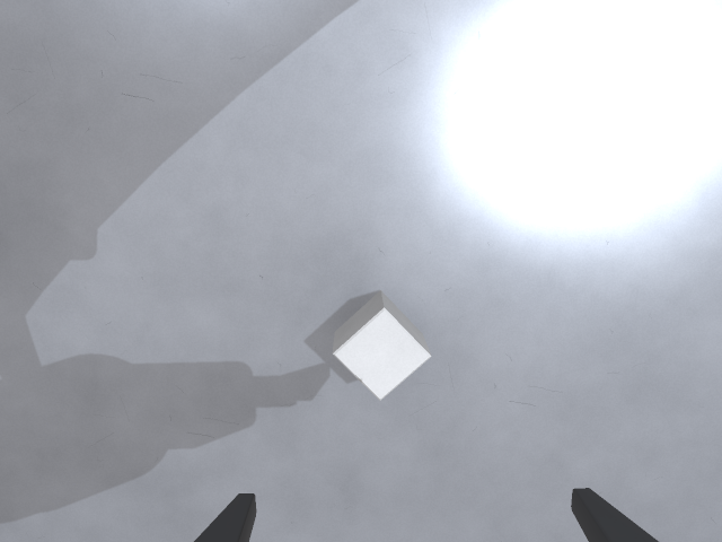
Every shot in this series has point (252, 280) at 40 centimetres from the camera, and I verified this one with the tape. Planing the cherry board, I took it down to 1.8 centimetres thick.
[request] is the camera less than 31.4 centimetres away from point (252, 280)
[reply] No
